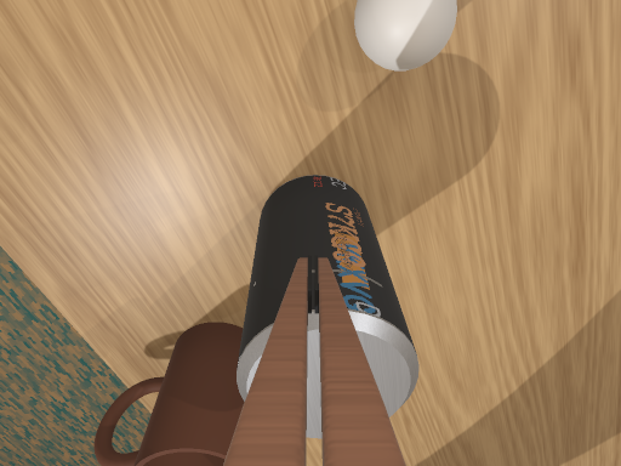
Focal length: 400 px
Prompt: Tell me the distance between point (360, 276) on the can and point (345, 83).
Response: About 109 millimetres.

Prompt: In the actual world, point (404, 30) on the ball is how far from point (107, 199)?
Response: About 184 millimetres.

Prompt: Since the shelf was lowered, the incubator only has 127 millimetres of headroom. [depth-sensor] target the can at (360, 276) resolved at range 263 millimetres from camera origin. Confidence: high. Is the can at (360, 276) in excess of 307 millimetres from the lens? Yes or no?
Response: No.

